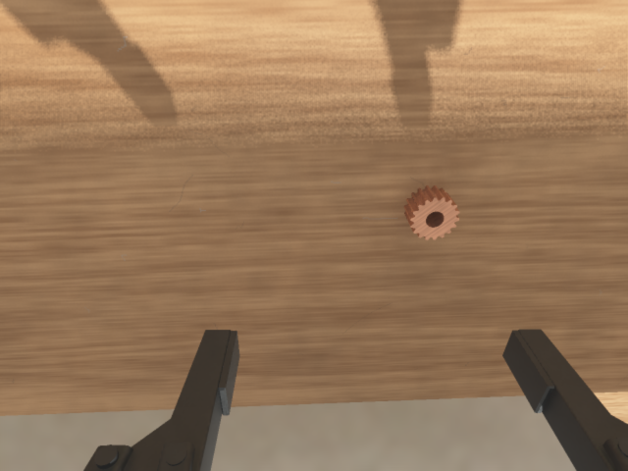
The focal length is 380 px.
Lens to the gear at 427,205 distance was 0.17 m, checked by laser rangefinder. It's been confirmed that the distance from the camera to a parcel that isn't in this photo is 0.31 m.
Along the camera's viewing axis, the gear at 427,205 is 0.17 m out.
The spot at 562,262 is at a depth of 0.21 m.
